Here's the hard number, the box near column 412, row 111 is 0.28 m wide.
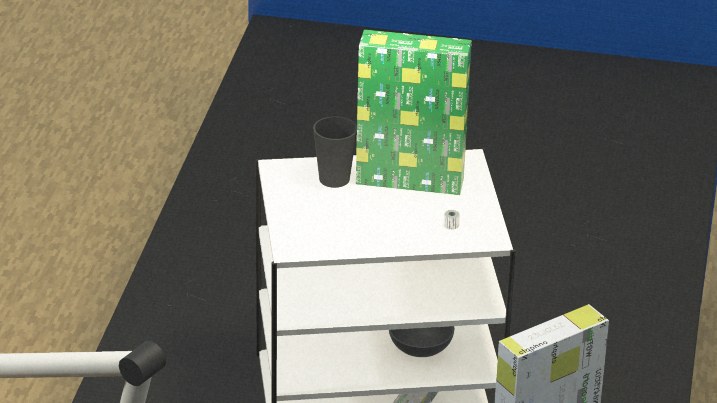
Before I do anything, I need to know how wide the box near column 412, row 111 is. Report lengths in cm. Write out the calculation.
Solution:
Physical size = 28.0 cm, as given
No estimate is needed, so the answer is 28.0 cm.
